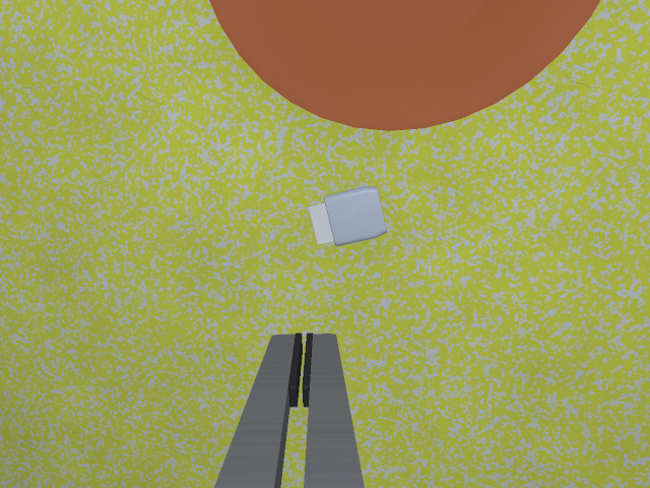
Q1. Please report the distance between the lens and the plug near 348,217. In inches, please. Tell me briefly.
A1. That's 7.7 inches.

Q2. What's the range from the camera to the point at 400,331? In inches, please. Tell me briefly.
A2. I'd say 8.5 inches.

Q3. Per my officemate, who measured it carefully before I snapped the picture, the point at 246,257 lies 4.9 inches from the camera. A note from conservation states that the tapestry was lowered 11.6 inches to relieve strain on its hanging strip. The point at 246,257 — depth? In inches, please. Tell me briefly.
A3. The depth is 4.9 inches.

